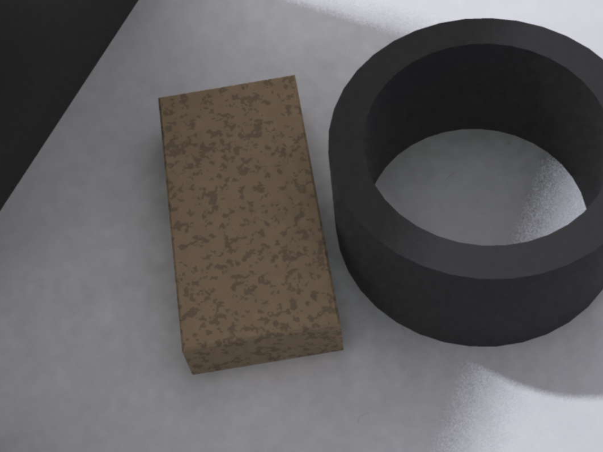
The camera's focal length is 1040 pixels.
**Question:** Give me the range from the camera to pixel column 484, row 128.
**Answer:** 38.2 cm

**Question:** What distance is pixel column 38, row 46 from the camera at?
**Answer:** 37.1 cm

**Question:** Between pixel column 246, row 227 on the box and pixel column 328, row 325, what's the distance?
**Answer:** 4.5 cm

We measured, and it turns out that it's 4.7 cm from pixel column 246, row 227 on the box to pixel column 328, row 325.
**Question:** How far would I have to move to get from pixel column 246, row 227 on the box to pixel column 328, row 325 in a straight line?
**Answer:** 4.7 cm

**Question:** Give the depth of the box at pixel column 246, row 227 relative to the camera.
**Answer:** 35.8 cm

